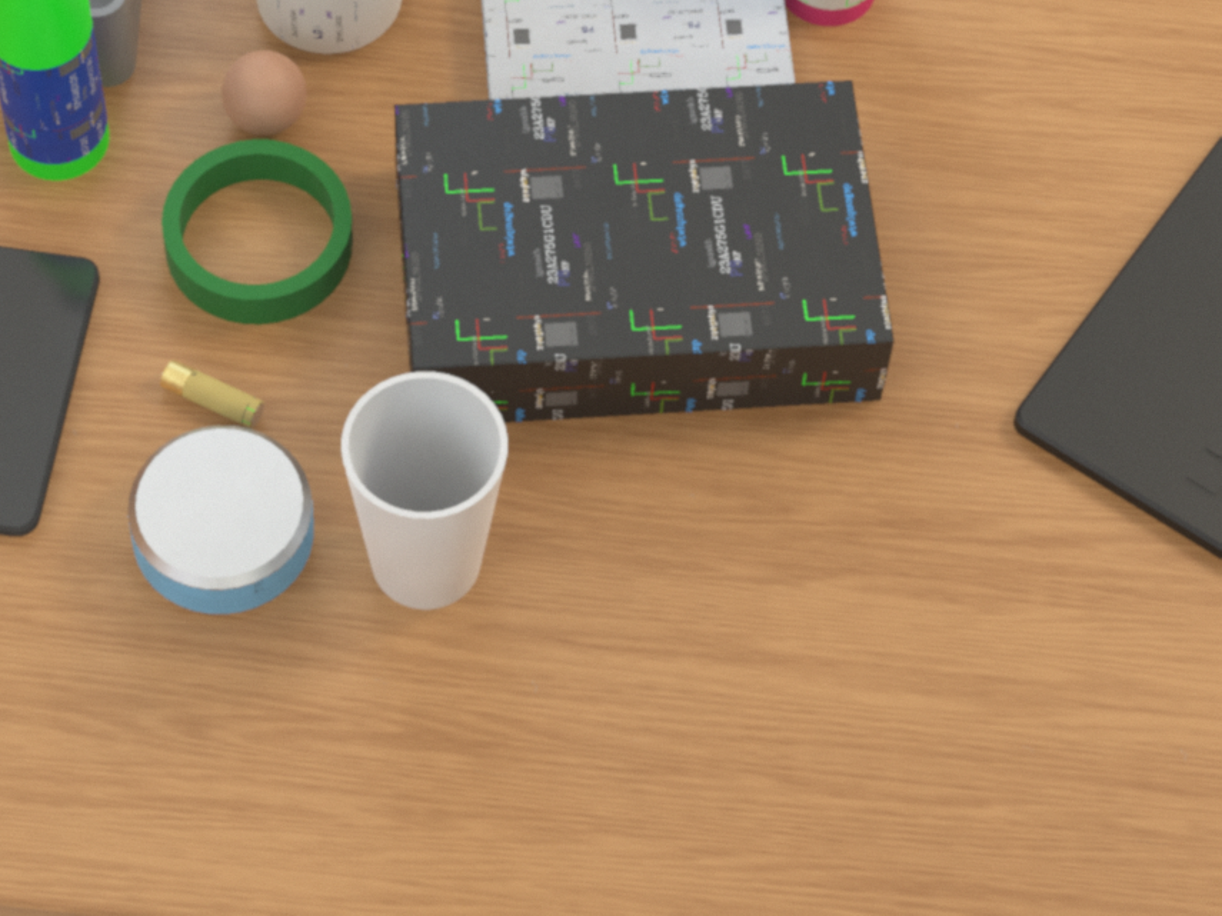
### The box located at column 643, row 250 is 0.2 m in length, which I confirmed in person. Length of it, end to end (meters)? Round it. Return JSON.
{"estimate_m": 0.2}

